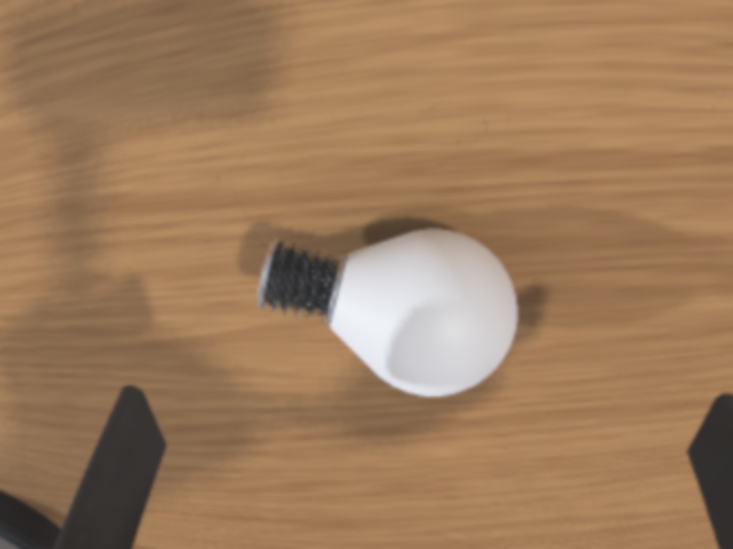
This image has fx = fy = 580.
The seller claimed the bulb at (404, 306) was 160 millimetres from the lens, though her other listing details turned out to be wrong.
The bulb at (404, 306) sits 115 millimetres from the camera.
